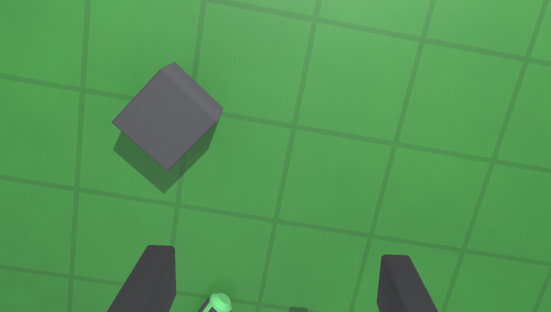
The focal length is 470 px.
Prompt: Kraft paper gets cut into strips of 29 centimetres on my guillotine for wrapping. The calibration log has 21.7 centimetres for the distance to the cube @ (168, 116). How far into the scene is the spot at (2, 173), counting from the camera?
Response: 26.1 centimetres

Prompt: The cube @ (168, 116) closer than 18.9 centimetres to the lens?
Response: no

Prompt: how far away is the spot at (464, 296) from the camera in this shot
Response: 28.9 centimetres

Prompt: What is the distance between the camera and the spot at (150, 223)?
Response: 27.1 centimetres

